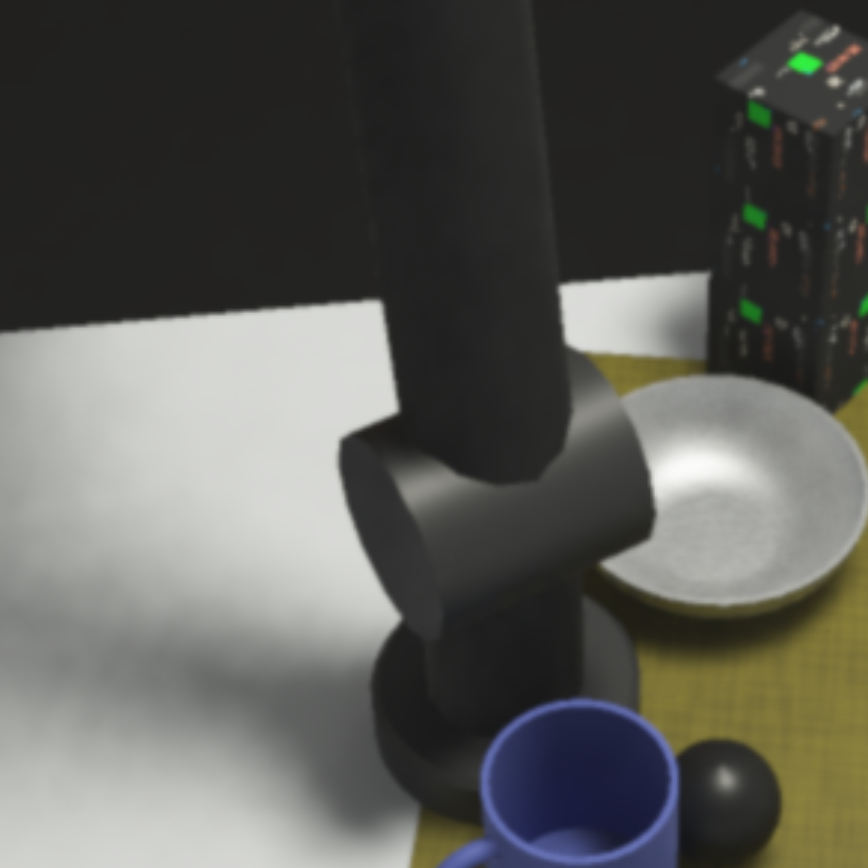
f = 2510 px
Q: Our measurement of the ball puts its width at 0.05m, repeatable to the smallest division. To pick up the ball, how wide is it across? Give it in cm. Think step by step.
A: Real size ≈ 5.0 cm (your figure)
Answer: 5.0 cm
